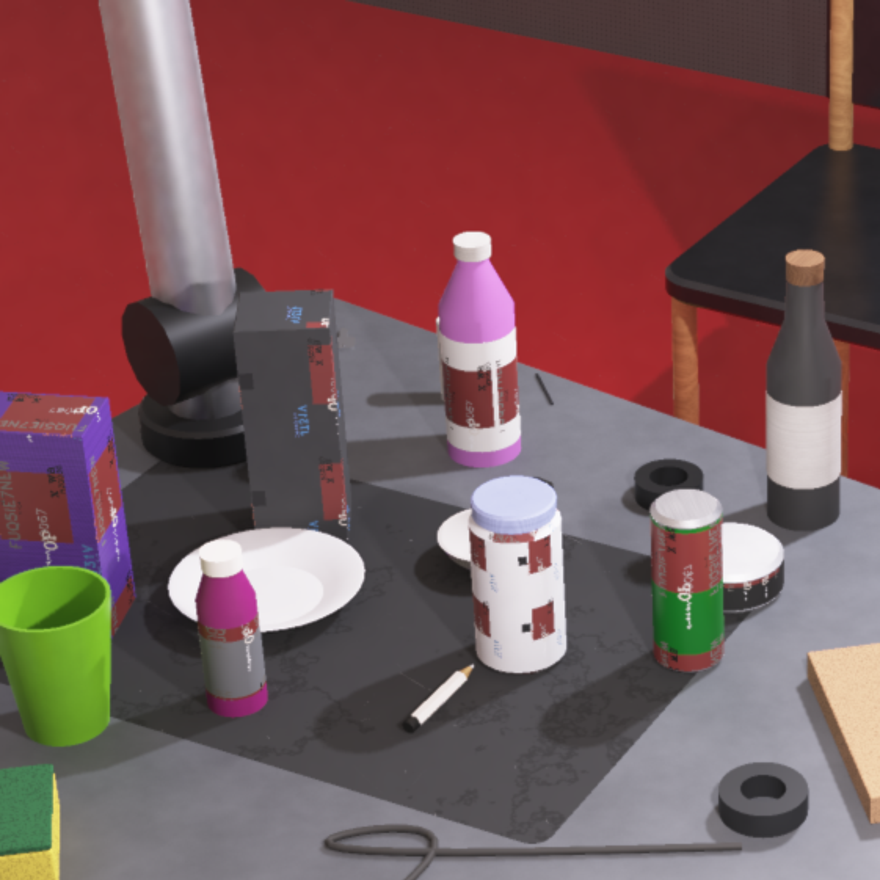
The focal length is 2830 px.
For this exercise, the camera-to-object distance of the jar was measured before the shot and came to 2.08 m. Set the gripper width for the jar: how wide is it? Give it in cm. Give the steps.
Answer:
Depth = 208.0 cm (from the question)
Edges: (472, 577), (561, 573)
Span in the image = √((561 - 472)² + (577 - 573)²) = 89 px
Real span = depth · span in the image / focal length = 208.0 · 89 / 2830 = 6.5 cm
